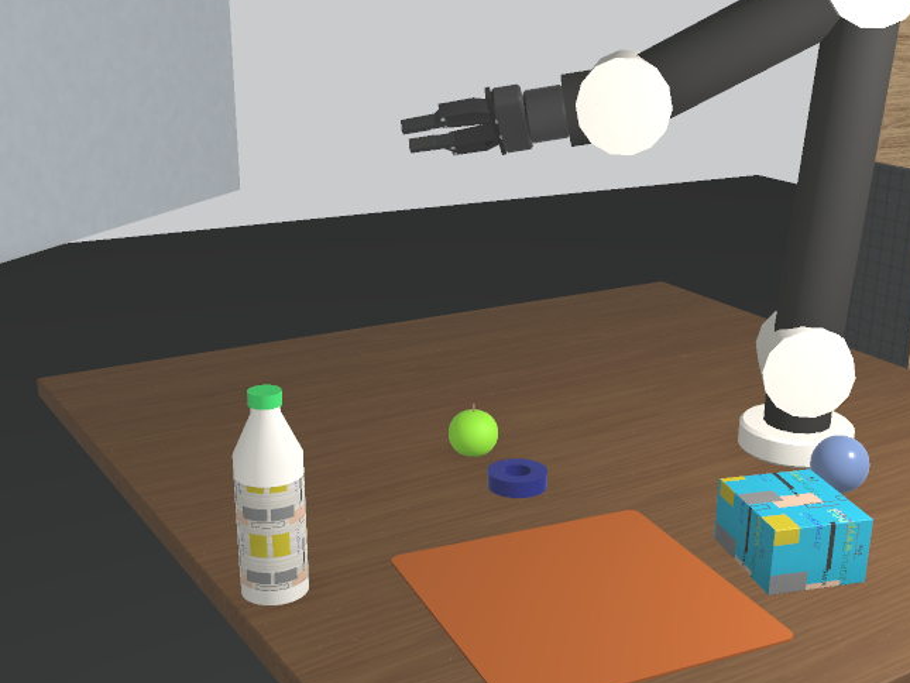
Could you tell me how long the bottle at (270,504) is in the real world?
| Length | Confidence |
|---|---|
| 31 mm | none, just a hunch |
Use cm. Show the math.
Distance: about 109.6 cm
Endpoints: (264, 385), (274, 604)
Size in the image = sqrt((274 - 264)^2 + (604 - 385)^2) = 219 px
Focal length: about 1220 px
Physical size = distance * size in the image / focal length = 109.6 * 219 / 1220 = 19.7 cm
